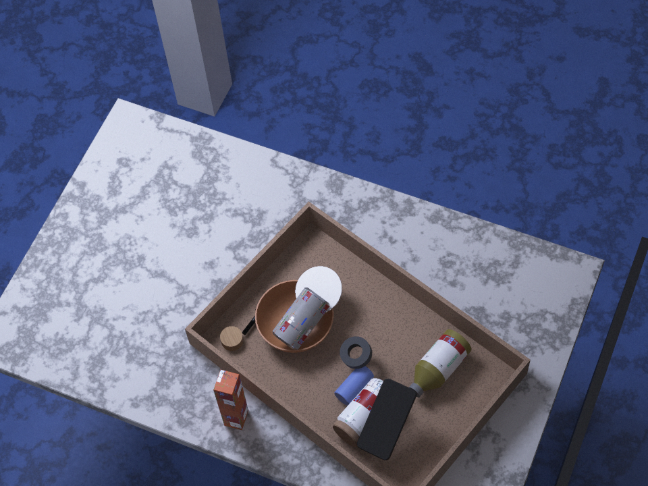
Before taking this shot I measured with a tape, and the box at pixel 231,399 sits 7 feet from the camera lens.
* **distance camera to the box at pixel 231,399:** 7 feet
